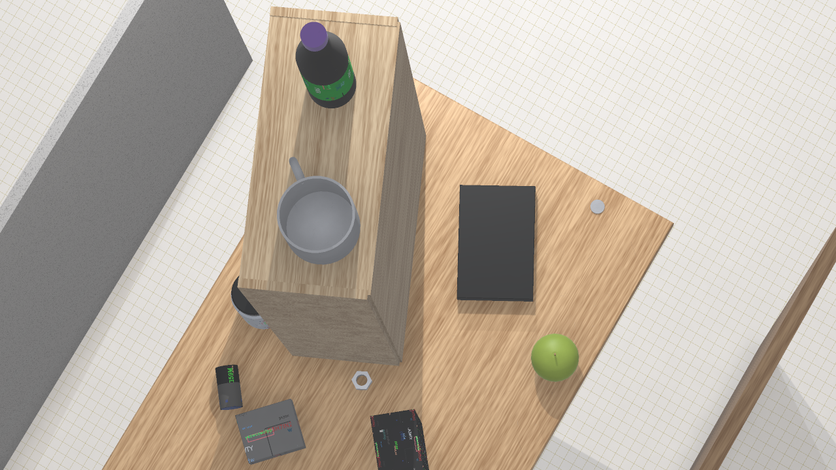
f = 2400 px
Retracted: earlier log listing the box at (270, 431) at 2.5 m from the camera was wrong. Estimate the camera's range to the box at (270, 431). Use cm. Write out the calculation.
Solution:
Real size ≈ 8.4 cm
Edges: (242, 440), (298, 423)
Size in pixels = sqrt((298 - 242)^2 + (440 - 423)^2) = 59 px
Distance = focal length * real size / size in pixels = 2400 * 8.4 / 59 = 341.7 cm
